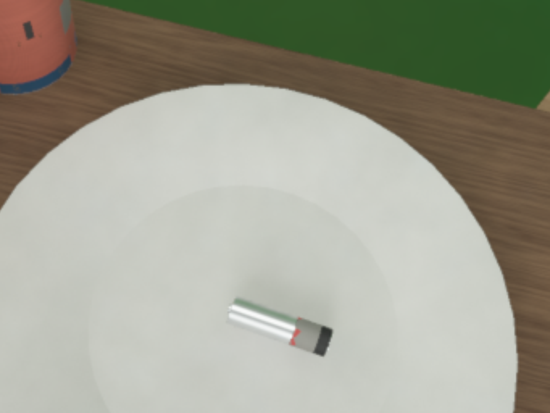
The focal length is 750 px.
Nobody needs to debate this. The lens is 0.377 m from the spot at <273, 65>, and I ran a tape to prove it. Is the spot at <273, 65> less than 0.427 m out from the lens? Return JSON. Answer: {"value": true}
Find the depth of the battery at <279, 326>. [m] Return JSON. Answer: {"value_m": 0.304}
